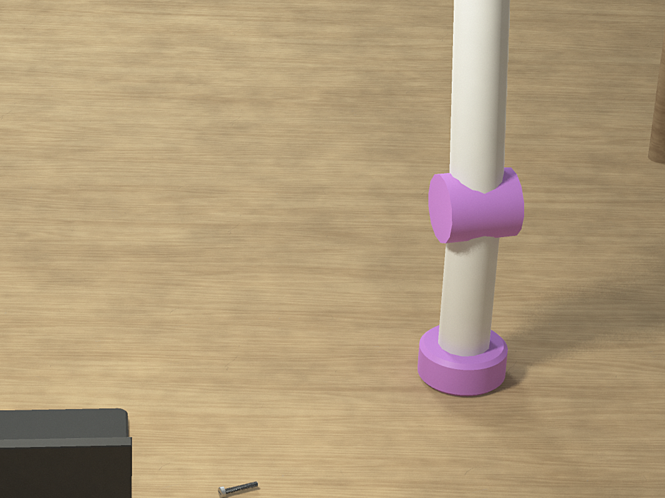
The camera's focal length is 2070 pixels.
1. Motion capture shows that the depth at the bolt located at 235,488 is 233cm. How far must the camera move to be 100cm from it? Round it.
133cm
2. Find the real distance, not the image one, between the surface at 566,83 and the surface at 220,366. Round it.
roughly 104cm
